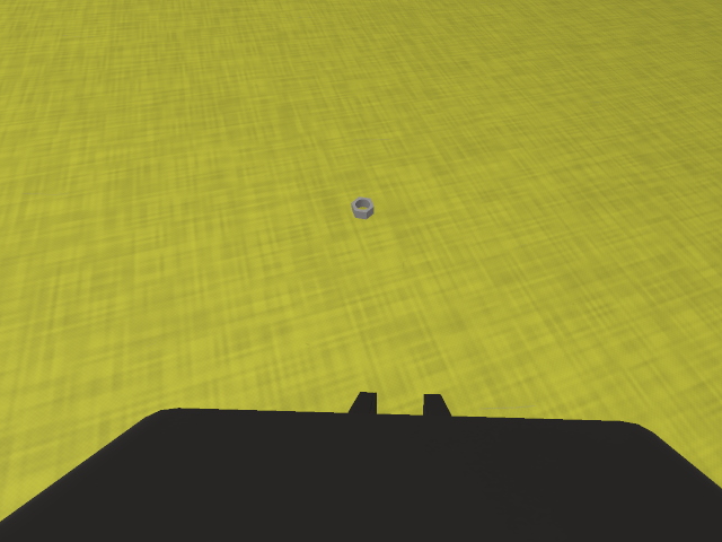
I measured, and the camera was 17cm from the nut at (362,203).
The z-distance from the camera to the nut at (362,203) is 17cm.
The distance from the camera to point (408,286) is 15cm.
